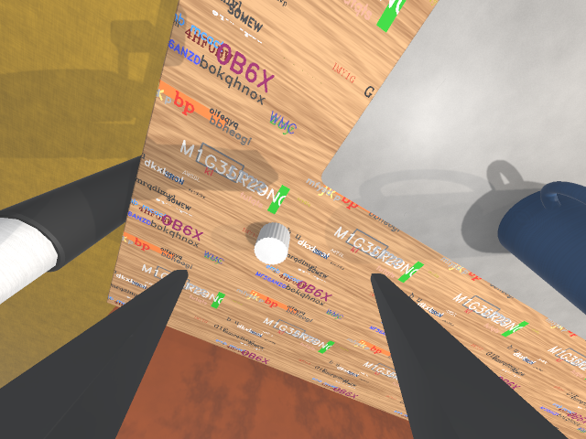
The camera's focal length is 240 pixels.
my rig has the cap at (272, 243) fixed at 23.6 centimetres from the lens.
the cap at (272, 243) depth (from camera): 23.6 centimetres
